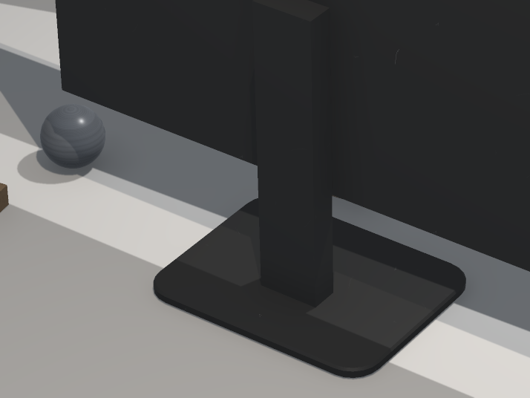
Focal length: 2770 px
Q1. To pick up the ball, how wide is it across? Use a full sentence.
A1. Measured across, the ball comes to 0.06 metres.

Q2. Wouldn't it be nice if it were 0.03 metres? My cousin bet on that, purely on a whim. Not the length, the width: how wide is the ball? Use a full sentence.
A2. The true width of the ball is 0.06 metres.

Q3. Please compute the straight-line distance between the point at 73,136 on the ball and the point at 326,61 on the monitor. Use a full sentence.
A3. The direct distance between the point at 73,136 on the ball and the point at 326,61 on the monitor works out to 0.35 metres.

